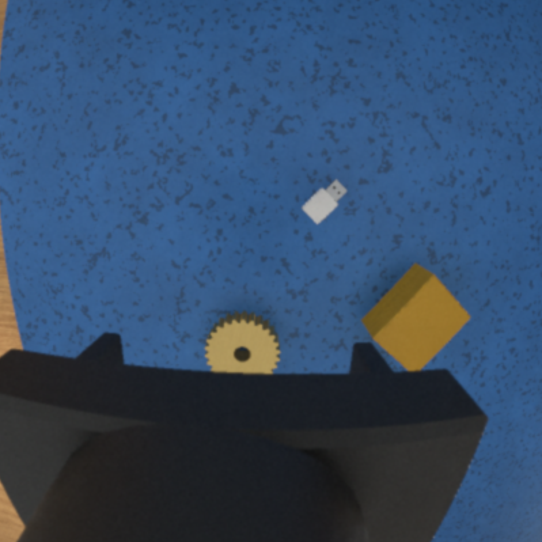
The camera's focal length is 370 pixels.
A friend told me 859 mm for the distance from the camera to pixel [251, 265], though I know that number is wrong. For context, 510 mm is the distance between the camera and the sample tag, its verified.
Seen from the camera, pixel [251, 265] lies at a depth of 282 mm.
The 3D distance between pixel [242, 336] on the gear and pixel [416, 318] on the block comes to 132 mm.
